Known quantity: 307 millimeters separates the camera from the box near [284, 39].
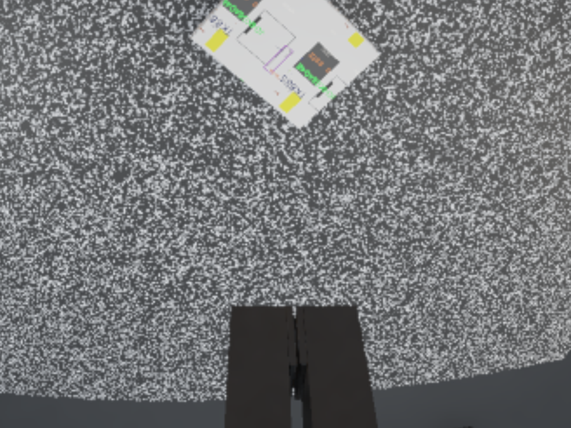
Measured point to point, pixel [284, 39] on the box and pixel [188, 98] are 91 millimeters apart.
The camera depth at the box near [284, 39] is 307 millimeters.
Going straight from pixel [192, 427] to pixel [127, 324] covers 1786 millimeters.
